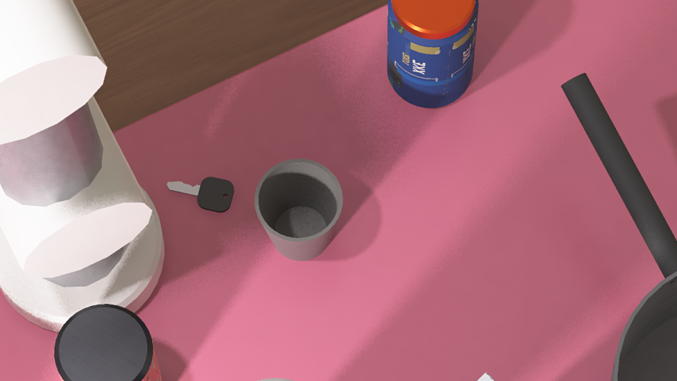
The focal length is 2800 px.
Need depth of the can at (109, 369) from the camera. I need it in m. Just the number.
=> 2.08
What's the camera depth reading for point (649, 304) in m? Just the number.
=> 2.11
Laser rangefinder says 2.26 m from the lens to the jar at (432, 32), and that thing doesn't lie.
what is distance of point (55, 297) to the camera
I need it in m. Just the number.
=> 2.32
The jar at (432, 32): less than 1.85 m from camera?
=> Nope
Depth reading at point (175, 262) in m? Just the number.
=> 2.37
